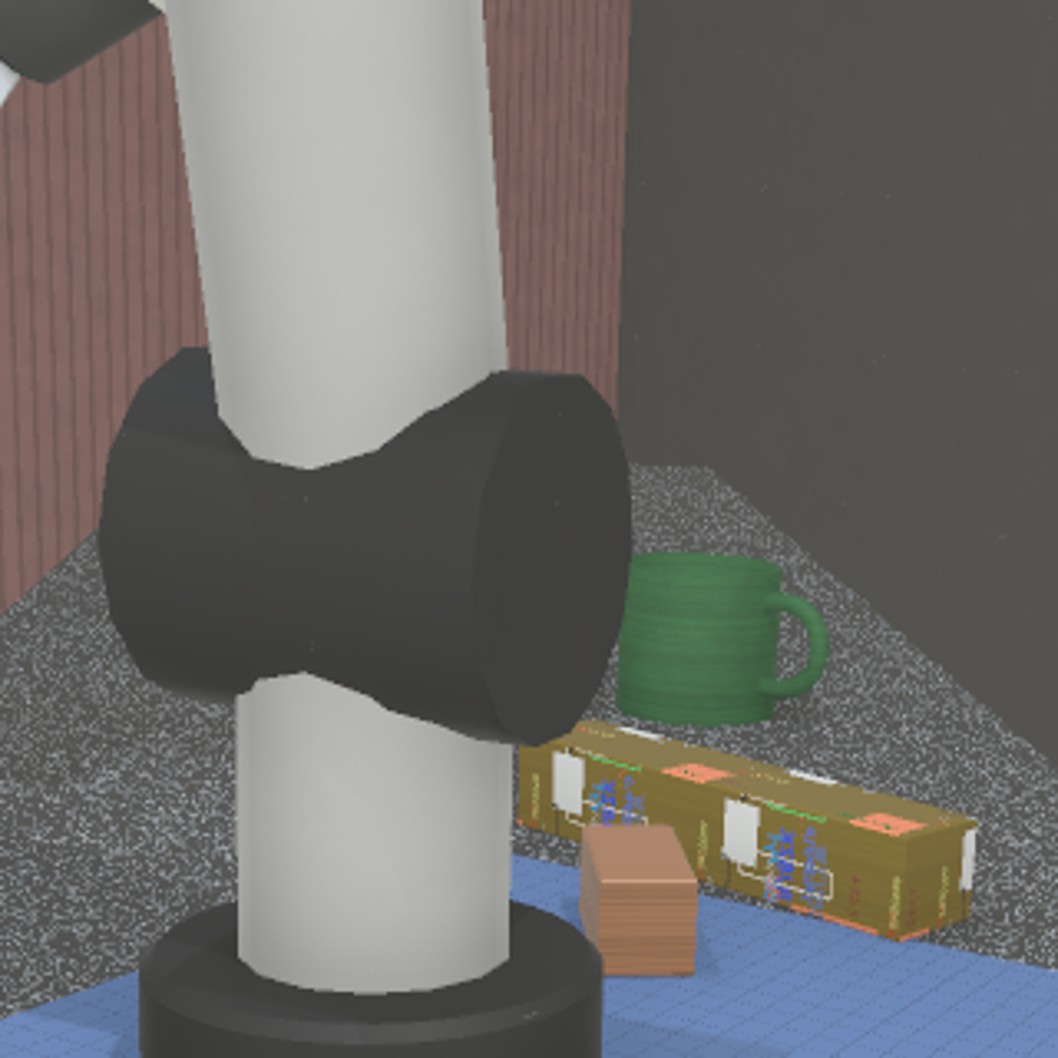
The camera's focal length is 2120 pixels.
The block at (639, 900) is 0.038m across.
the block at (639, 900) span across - 0.038m
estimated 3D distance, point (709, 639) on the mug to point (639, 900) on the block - 0.379m
